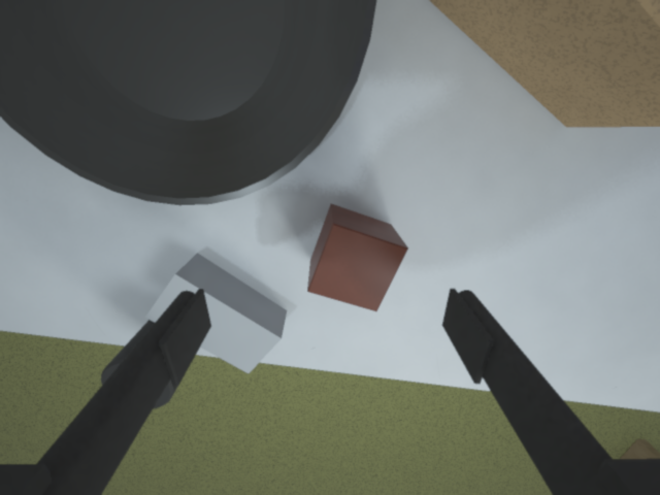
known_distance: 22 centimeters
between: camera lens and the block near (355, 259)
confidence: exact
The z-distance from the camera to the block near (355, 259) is 22 centimeters.
